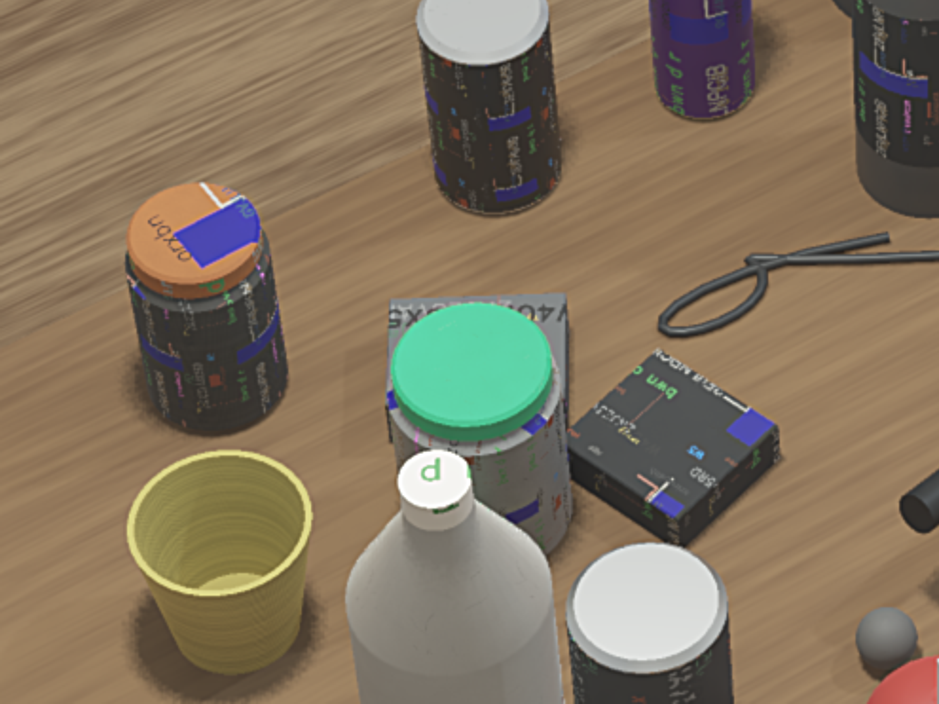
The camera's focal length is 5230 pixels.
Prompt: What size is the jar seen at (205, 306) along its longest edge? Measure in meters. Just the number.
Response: 0.13

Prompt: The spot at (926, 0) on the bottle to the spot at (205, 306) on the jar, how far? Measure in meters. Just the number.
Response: 0.38

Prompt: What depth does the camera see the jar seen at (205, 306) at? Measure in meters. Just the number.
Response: 2.52

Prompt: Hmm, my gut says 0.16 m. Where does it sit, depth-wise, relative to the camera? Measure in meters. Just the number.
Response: 2.52

